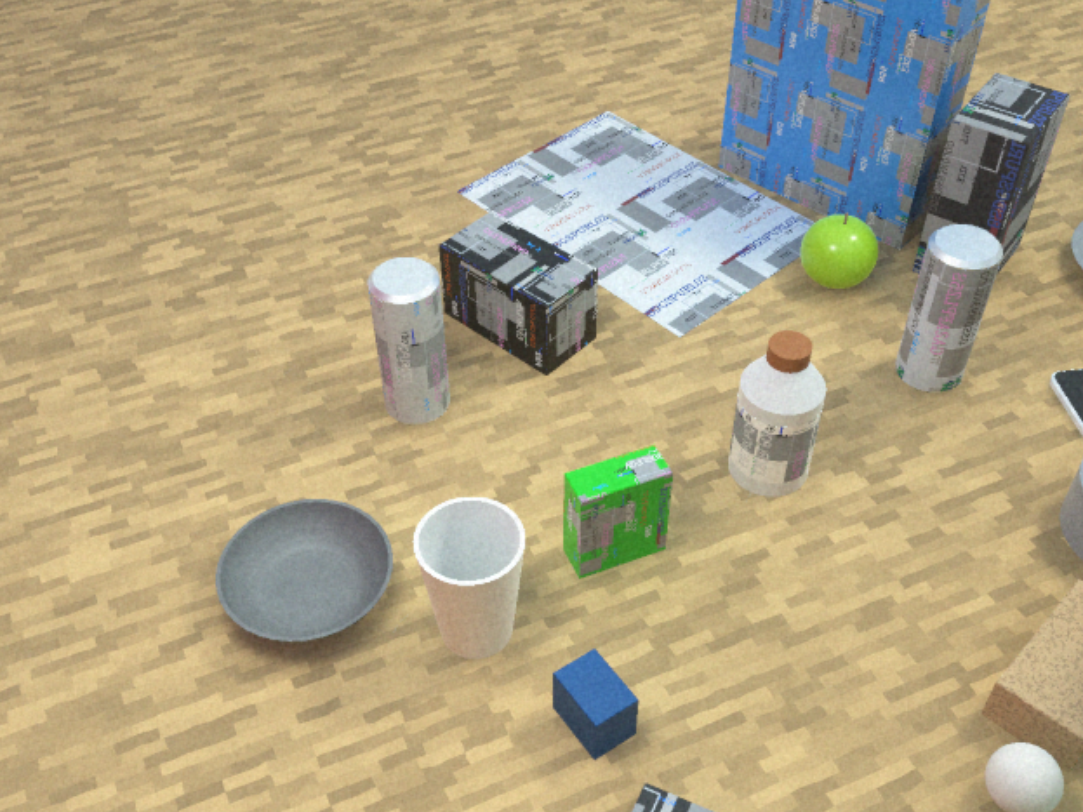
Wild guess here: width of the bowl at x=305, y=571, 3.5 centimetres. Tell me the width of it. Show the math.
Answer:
Distance from the camera: about 84.0 cm
Edge pixels: (216, 571), (390, 571)
Size in the image = 390 - 216 = 174 px
Focal length: about 1210 px
Real size = distance from the camera * size in the image / focal length = 84.0 * 174 / 1210 = 12.1 cm
